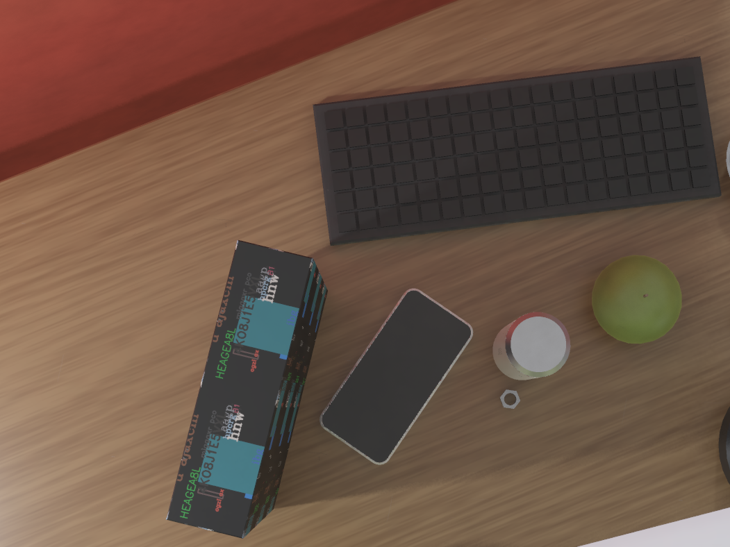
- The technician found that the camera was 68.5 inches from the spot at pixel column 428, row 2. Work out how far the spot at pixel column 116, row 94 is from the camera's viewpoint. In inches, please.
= 62.9
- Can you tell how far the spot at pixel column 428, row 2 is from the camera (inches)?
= 68.5
